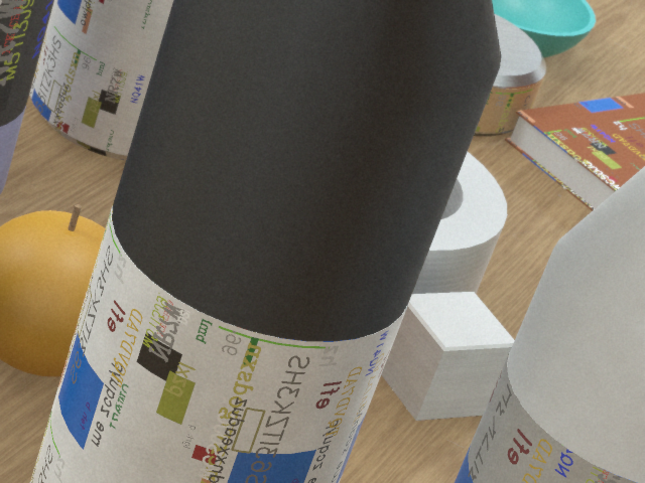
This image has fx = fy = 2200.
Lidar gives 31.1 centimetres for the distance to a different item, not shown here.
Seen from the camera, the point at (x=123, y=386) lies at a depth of 60.6 centimetres.
